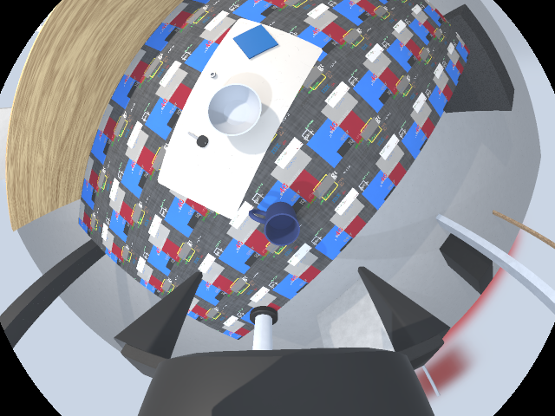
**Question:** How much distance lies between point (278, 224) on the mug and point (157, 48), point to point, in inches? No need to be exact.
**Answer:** 22

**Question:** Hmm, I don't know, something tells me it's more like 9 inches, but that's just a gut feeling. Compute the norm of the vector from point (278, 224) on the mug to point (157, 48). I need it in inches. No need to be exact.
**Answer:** 22

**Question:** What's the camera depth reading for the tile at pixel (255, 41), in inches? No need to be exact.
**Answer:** 12

